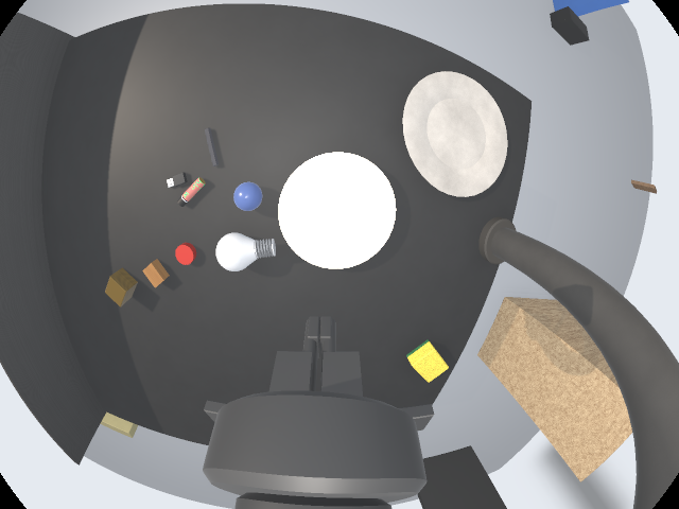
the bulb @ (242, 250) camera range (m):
0.313
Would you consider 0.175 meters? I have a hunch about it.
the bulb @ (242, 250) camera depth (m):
0.313
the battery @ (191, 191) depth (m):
0.307
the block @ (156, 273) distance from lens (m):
0.328
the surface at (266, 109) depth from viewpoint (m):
0.301
